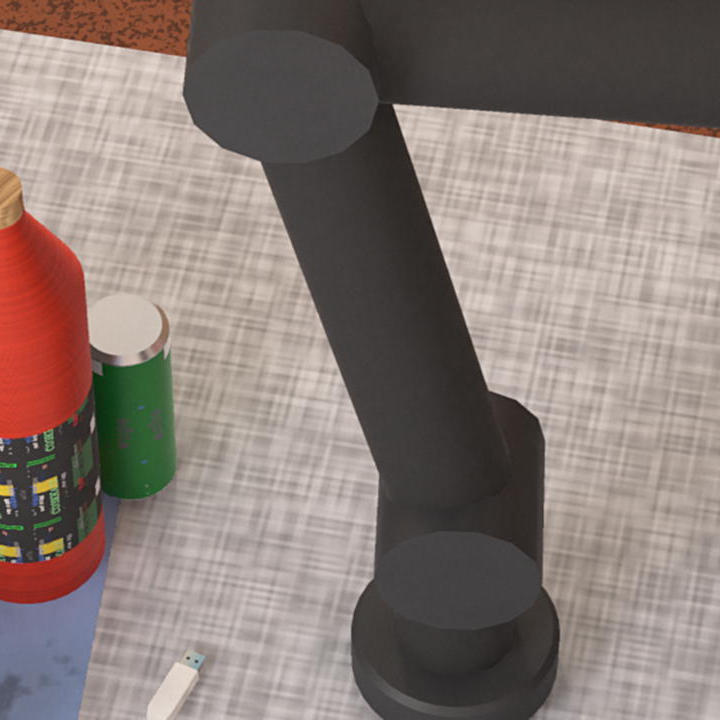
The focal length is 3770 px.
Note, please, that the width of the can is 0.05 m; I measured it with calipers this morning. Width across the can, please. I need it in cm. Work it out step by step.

Real span ~ 5.0 cm (as stated)
So the width is 5.0 cm.
